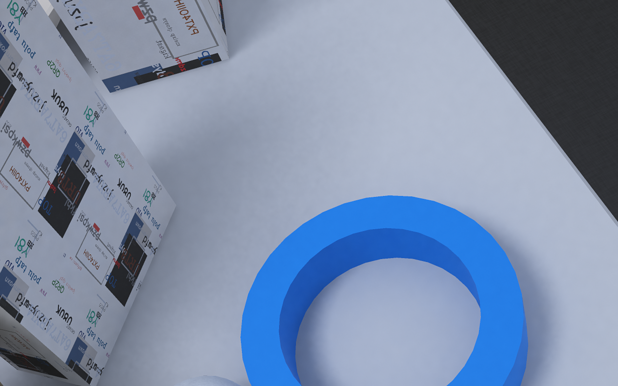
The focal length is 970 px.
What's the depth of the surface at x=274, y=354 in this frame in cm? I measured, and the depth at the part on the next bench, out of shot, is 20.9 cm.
Estimated at 36.3 cm.

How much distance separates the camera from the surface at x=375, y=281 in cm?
About 39.7 cm from the camera.

